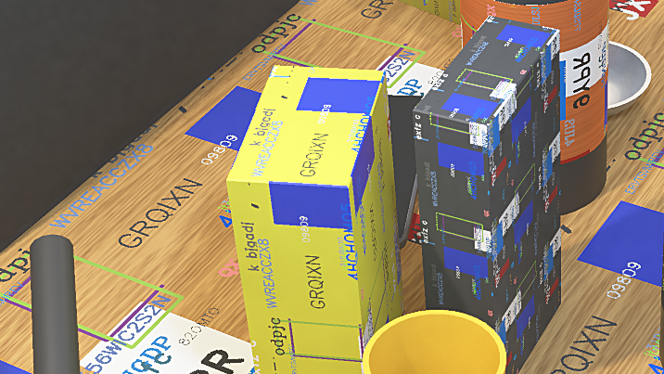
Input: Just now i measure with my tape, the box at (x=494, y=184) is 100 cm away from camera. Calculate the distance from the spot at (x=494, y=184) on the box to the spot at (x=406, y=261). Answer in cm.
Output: 23.7 cm
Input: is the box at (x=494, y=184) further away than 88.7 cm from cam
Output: Yes.
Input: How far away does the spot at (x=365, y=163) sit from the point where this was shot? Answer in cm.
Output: That's 101 cm.
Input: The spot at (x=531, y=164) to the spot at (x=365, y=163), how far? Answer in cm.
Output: It comes to 11.2 cm.
